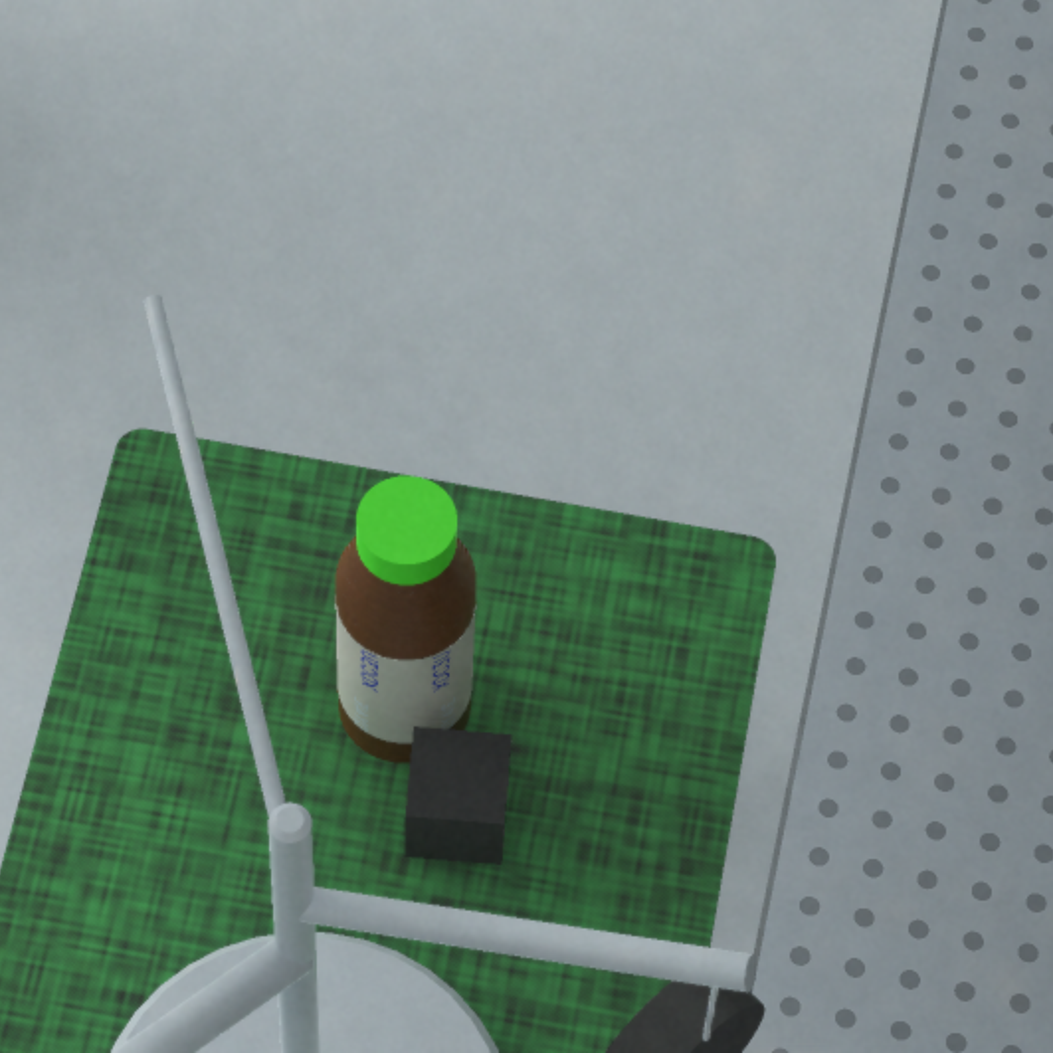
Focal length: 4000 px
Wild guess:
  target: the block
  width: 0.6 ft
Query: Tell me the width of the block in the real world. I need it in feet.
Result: 0.1 ft
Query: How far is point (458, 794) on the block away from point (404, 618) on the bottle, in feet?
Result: 0.2 ft
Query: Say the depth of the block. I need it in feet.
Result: 4.1 ft
